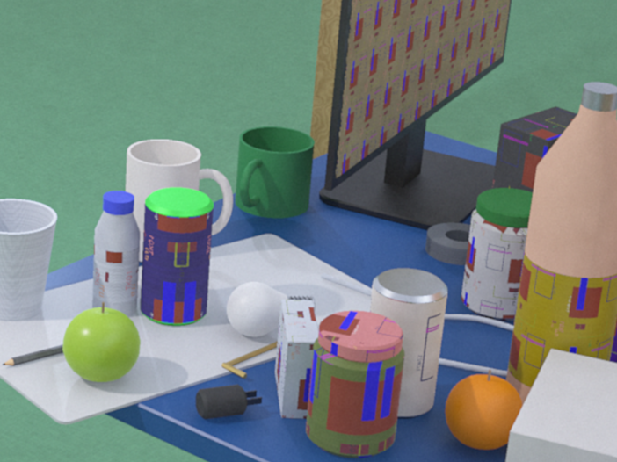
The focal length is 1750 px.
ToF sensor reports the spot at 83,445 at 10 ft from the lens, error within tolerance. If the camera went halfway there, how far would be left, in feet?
5
